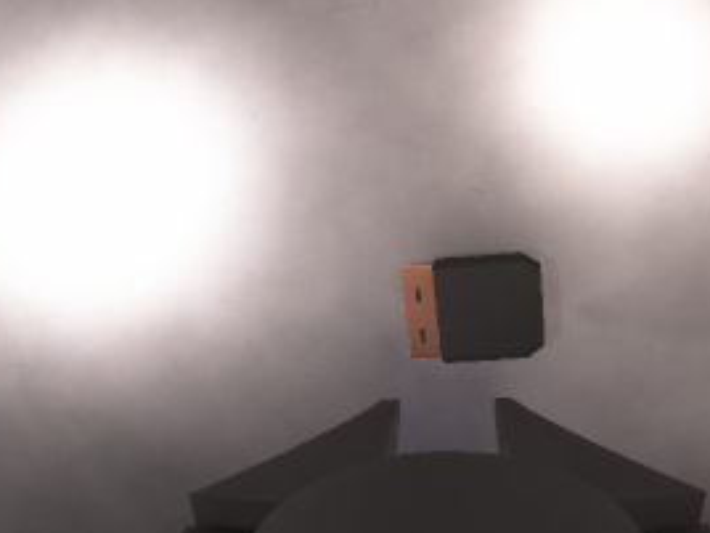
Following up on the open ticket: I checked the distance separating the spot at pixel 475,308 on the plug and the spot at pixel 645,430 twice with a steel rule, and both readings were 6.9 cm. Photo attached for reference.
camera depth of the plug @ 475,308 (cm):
17.1
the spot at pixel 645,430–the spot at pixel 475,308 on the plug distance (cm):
6.9
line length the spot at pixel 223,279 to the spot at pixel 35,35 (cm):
11
